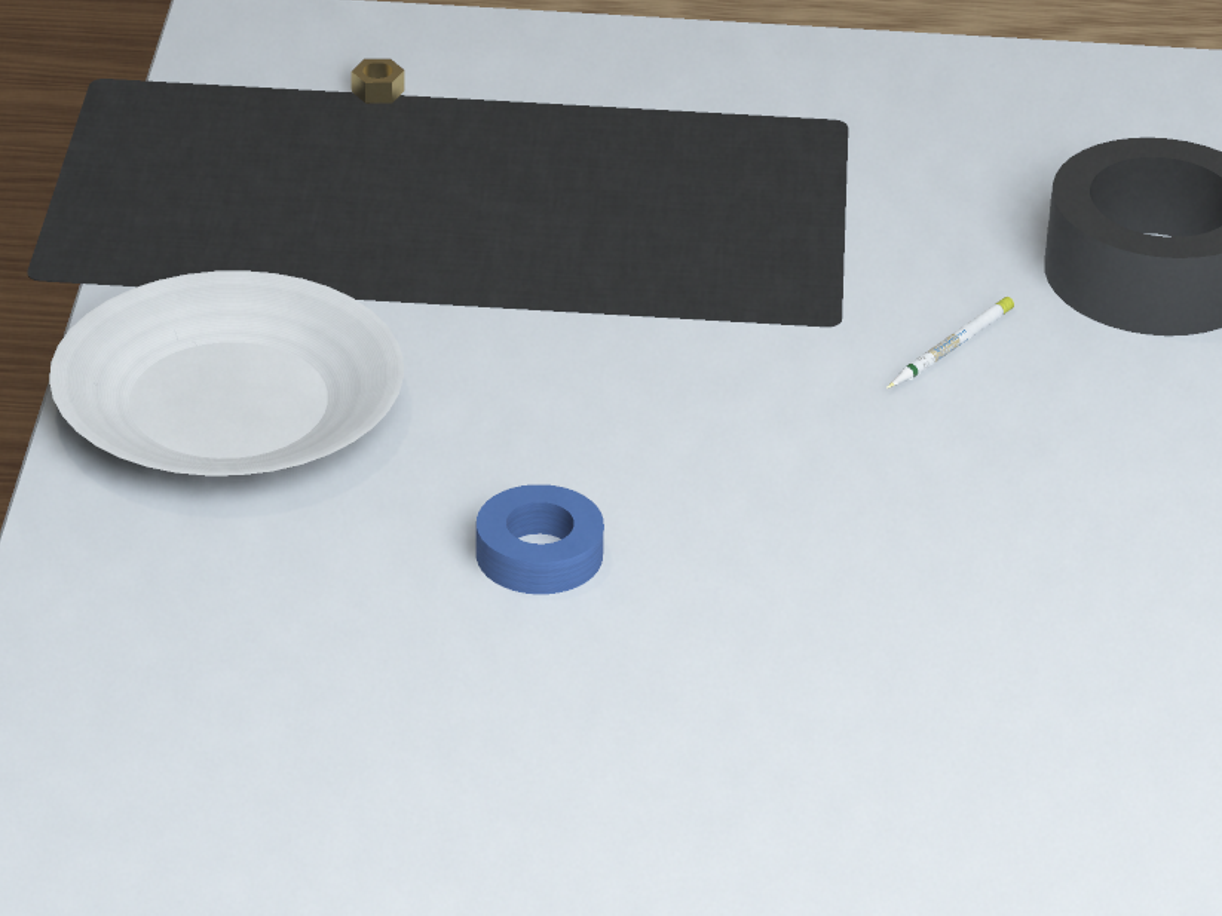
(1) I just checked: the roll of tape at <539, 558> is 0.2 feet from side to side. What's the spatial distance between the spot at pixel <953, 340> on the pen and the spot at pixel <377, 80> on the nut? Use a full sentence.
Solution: A straight line from the spot at pixel <953, 340> on the pen to the spot at pixel <377, 80> on the nut would be 1.3 feet long.
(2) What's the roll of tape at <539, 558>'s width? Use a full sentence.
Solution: The physical width of the roll of tape at <539, 558> comes out to 0.2 feet.
